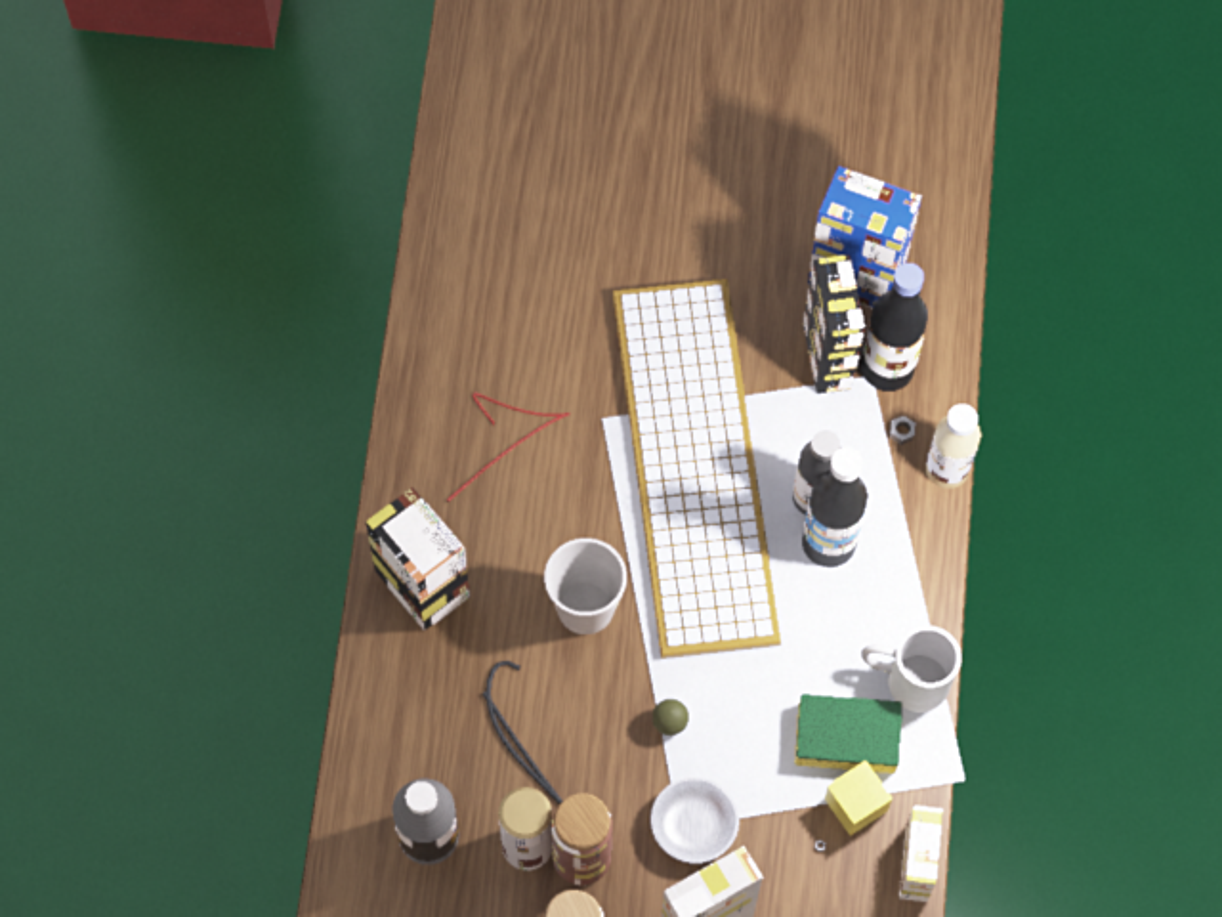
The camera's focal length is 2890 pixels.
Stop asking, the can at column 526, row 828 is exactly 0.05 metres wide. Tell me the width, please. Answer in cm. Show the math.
True size = 5.0 cm (given)
Answer: 5.0 cm
